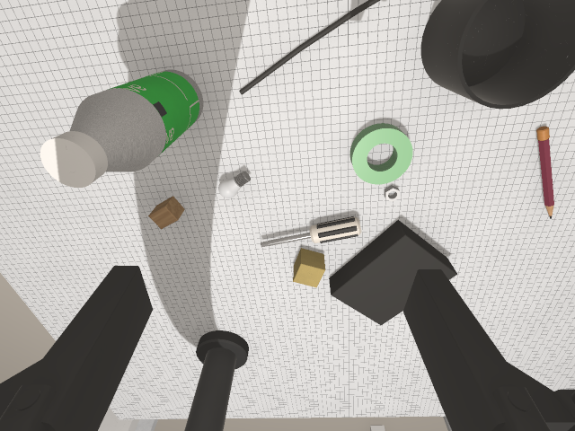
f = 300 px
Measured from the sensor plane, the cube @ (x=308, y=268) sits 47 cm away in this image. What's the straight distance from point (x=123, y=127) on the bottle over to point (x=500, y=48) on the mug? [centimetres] 39.3 cm.
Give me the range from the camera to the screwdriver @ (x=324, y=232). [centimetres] 44.9 cm.
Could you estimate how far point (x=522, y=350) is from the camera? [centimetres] 61.8 cm.
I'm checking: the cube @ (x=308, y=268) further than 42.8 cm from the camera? Yep.
